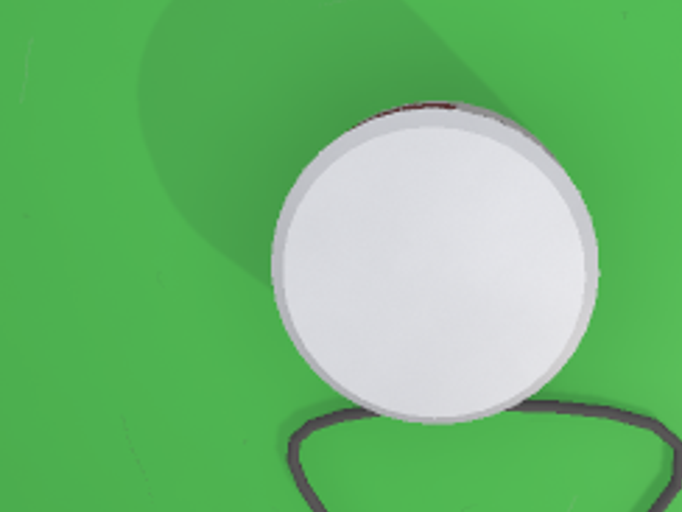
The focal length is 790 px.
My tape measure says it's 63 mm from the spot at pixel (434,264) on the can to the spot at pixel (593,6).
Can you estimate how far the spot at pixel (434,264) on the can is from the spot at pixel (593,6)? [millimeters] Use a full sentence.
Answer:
The spot at pixel (434,264) on the can and the spot at pixel (593,6) are 63 mm apart.
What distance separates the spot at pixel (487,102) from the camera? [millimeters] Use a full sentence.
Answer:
Along the camera's viewing axis, the spot at pixel (487,102) is 168 mm out.
